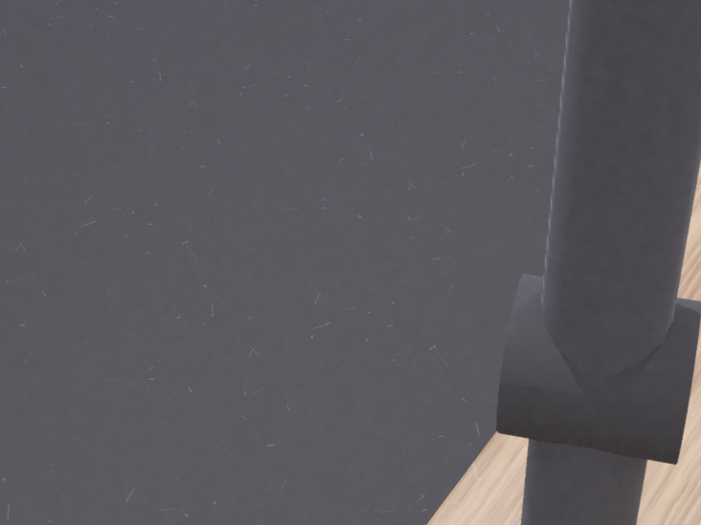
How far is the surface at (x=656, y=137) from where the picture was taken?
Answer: About 39.1 centimeters from the camera.
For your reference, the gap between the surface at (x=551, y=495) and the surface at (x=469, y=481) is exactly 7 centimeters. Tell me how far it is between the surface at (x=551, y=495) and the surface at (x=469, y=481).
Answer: I get 7 centimeters.
